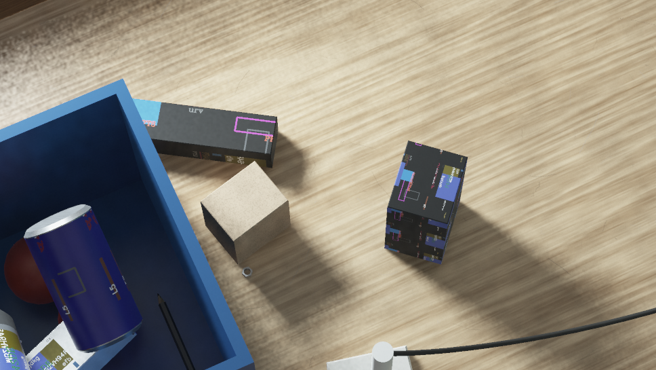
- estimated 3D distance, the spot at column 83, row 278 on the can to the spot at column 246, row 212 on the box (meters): 0.23
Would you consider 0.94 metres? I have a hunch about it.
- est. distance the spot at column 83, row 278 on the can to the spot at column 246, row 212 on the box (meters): 0.23
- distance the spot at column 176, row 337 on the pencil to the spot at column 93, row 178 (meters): 0.18
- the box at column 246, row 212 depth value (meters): 1.71
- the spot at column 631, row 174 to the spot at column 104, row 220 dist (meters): 0.55
